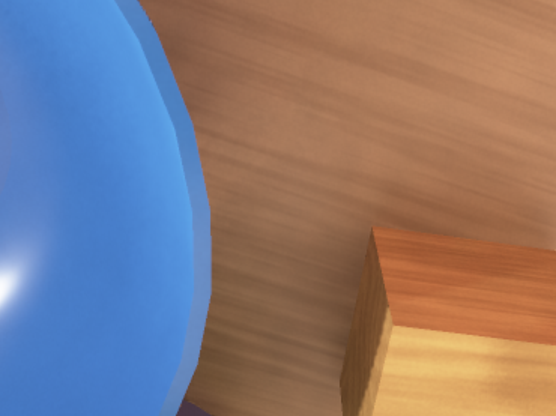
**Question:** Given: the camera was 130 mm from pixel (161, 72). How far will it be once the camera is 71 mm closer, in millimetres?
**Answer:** 59

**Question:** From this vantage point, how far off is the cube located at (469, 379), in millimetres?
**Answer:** 173

